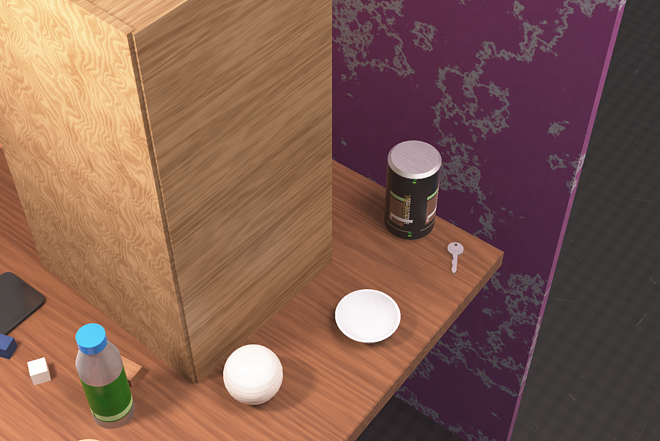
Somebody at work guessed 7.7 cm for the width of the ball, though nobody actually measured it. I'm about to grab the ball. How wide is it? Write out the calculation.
Depth: about 111.5 cm
Opposite edges: (223, 374), (282, 374)
Apparent size = 282 - 223 = 59 px
Focal length: about 1010 px
Actual size = depth * apparent size / focal length = 111.5 * 59 / 1010 = 6.5 cm
